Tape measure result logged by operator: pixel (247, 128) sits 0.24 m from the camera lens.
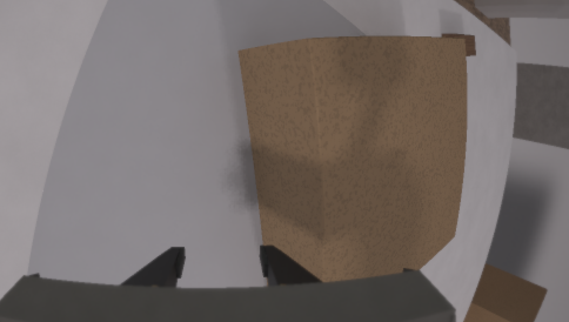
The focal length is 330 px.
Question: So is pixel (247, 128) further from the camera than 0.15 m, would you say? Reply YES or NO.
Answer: YES.

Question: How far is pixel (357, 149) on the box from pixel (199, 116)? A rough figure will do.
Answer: I get 0.11 m.

